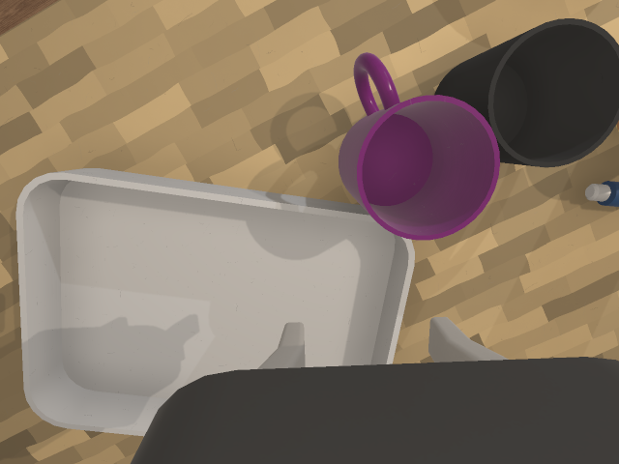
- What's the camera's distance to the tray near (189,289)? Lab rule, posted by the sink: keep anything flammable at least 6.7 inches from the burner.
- 12.9 inches
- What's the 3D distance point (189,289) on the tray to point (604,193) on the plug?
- 14.1 inches
